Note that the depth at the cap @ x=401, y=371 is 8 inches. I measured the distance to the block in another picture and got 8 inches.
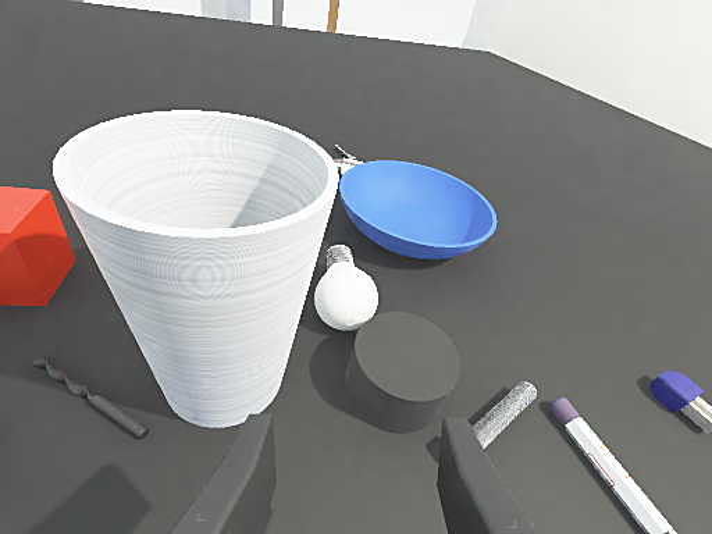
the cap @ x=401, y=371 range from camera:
8 inches.
